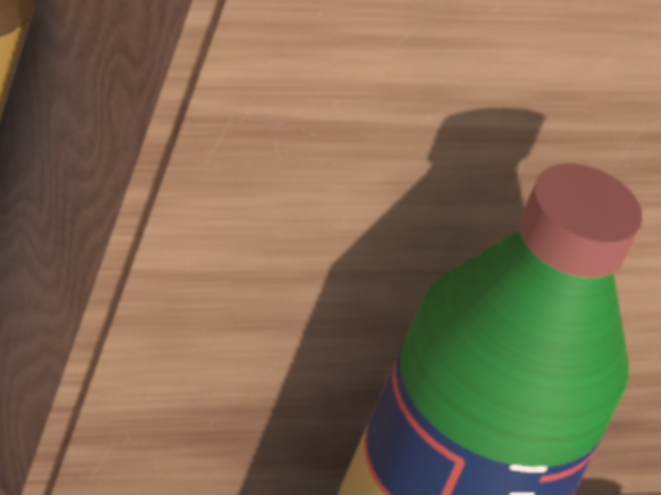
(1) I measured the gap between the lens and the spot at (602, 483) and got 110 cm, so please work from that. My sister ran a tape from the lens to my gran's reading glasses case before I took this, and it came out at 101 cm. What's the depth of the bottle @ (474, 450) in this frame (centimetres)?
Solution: 94 cm
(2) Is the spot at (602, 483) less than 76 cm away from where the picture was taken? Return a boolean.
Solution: false
